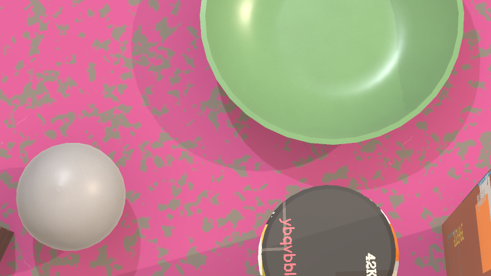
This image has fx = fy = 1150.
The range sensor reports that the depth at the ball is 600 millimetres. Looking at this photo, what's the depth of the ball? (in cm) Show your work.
Depth ≈ 60.0 cm (from the question)
No estimate is needed, so the answer is 60.0 cm.
